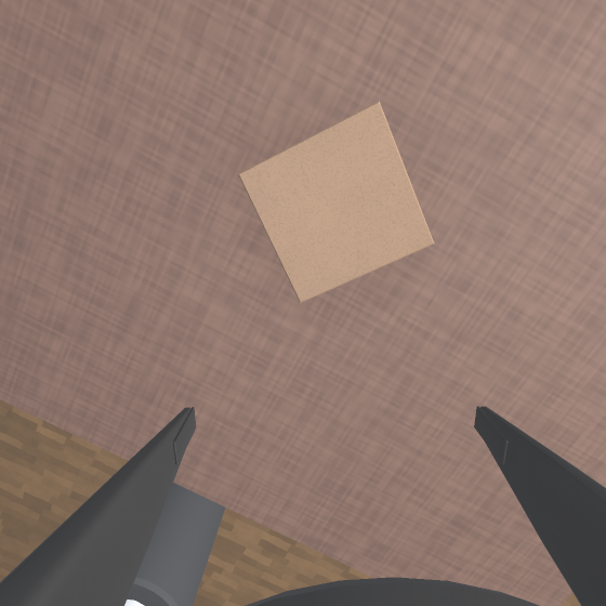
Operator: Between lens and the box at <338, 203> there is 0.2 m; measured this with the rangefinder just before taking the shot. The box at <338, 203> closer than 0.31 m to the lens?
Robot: yes
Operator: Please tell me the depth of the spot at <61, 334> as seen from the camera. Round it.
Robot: about 0.26 m
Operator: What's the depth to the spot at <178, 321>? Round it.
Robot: about 0.25 m
